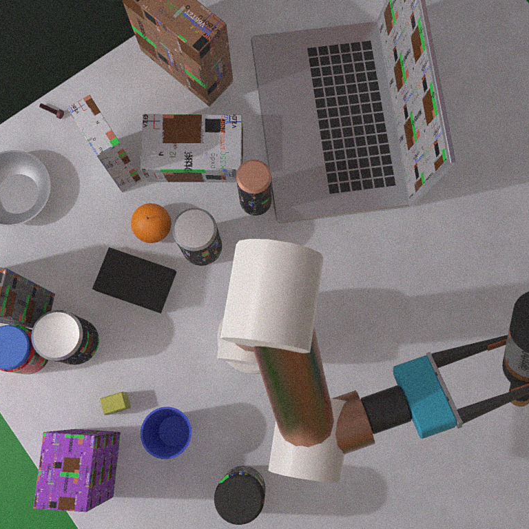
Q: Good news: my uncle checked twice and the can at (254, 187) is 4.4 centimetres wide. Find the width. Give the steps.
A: Real span = 4.4 cm (as stated)
No estimate is needed, so the answer is 4.4 cm.
